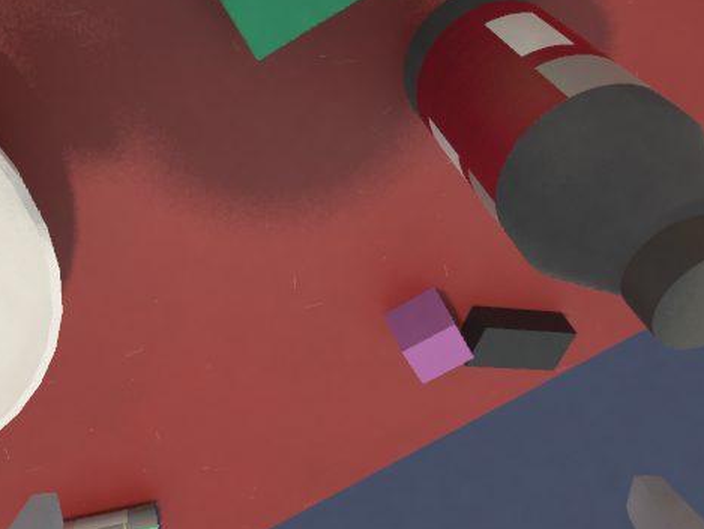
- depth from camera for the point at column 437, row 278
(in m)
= 0.343
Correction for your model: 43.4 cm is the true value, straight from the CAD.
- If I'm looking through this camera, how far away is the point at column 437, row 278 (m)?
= 0.434
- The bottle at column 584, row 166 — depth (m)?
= 0.236
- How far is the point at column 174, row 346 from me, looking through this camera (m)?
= 0.412
